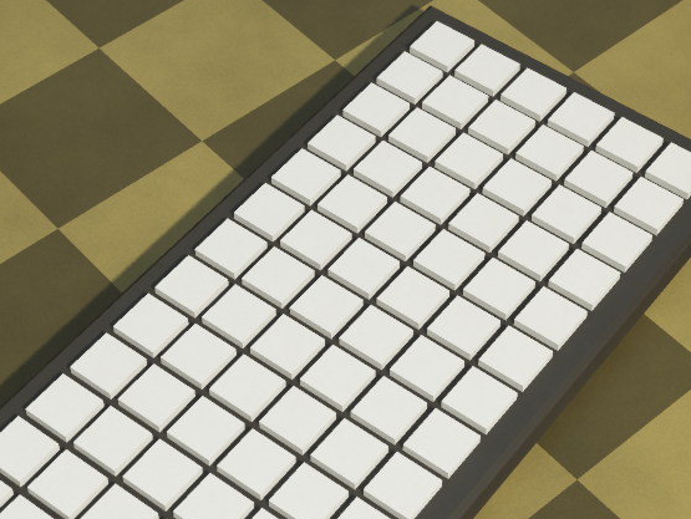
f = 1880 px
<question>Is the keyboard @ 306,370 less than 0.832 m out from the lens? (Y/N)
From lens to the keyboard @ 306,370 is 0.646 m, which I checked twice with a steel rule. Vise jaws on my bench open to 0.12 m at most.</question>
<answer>Y.</answer>
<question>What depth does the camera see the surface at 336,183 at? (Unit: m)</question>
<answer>In camera coordinates, the surface at 336,183 has a depth of 0.7 m.</answer>
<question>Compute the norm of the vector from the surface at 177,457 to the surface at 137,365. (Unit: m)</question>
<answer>The direct distance between the surface at 177,457 and the surface at 137,365 works out to 0.04 m.</answer>
